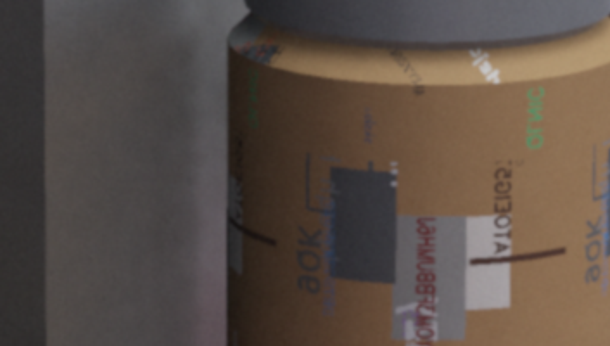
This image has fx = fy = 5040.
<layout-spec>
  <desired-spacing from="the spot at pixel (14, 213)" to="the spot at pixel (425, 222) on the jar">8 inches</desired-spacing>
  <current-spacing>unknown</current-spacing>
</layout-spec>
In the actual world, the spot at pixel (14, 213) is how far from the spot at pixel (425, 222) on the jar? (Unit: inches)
7.3
